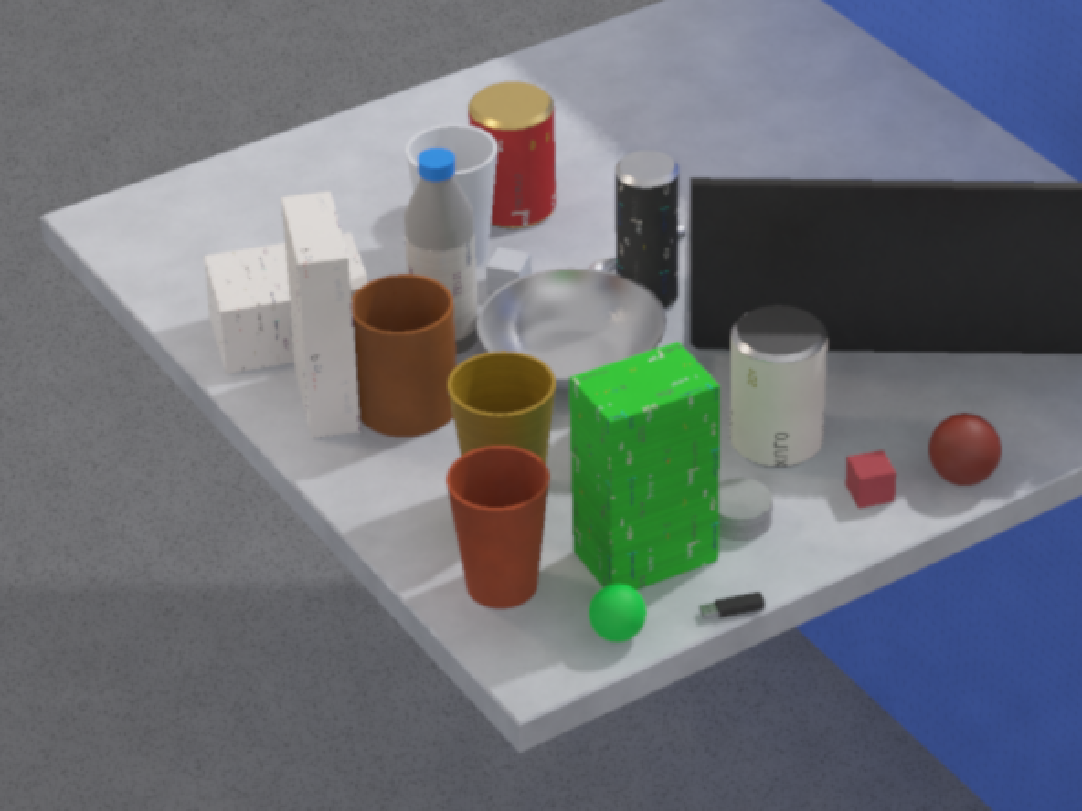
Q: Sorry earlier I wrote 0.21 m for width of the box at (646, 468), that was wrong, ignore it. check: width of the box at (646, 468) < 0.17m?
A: yes
